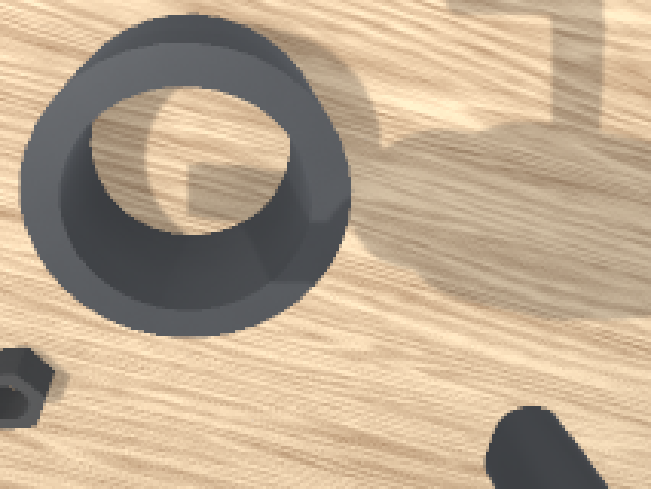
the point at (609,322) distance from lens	28.4 centimeters
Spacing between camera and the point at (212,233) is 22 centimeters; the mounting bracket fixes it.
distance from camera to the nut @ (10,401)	23.9 centimeters
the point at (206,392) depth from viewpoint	26.6 centimeters
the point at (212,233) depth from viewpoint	22 centimeters
